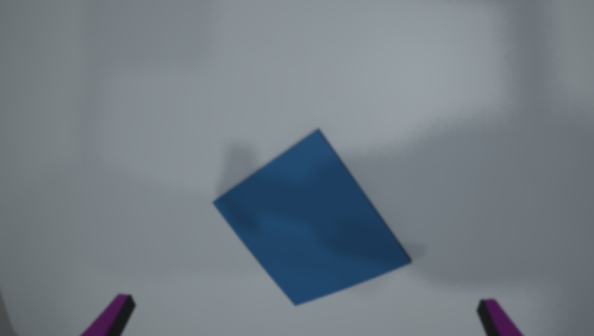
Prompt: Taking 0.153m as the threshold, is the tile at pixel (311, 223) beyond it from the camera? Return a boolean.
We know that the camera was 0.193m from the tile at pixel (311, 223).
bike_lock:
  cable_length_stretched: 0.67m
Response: True.

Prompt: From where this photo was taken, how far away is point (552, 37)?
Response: It's 0.115m away.

